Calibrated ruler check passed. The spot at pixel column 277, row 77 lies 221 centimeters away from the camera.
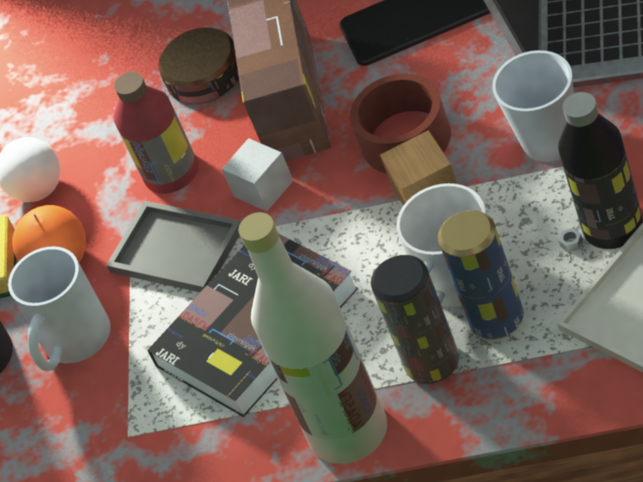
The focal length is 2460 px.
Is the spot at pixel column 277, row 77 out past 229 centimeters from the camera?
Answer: no
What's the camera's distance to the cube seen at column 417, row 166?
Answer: Depth: 215 centimeters.
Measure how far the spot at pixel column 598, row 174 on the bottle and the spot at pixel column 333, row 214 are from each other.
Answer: Straight line: 29 centimeters.
